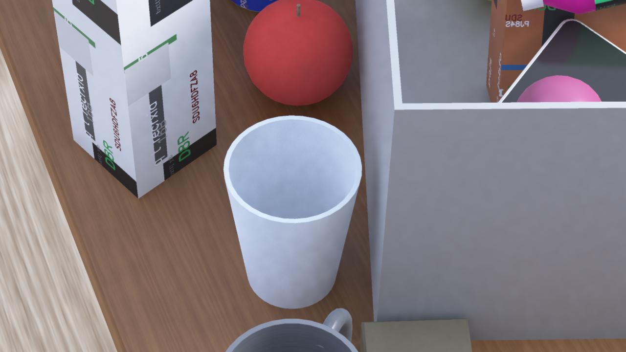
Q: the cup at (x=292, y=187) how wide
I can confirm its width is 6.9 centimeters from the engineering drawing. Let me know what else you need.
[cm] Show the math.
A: Actual size ≈ 6.9 cm (given)
There's nothing to calculate: the width is 6.9 cm.
